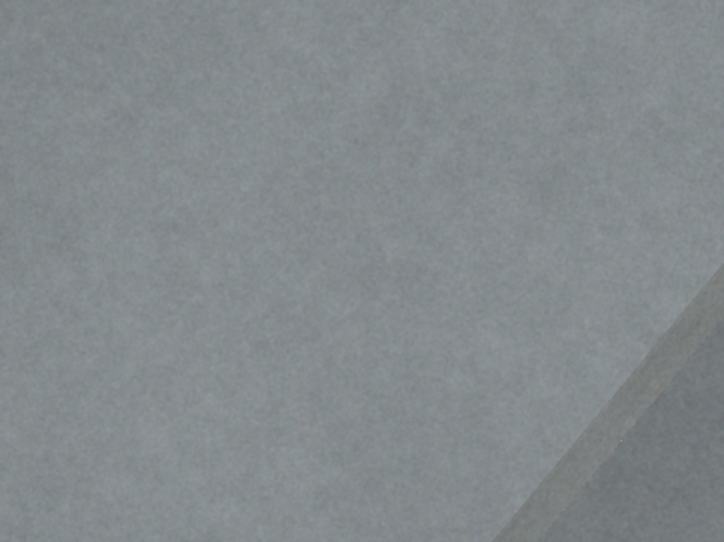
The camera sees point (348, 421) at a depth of 37 cm.
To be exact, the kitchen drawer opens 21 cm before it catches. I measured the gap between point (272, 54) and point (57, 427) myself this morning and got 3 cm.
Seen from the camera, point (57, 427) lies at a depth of 38 cm.
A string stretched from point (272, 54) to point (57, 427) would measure 3 cm.
